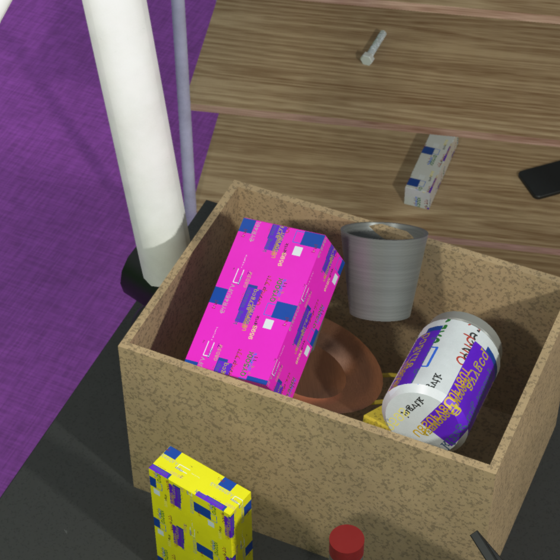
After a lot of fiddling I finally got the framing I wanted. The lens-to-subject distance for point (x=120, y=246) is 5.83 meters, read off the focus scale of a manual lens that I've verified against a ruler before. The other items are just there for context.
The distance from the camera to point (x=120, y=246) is 5.83 meters.
